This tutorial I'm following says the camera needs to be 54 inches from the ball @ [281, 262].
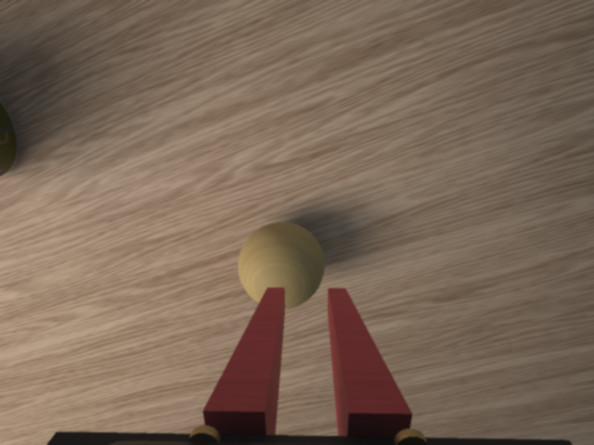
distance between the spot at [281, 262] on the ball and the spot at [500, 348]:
8.6 inches
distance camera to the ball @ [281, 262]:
7.1 inches
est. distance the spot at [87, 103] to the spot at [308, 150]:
5.6 inches
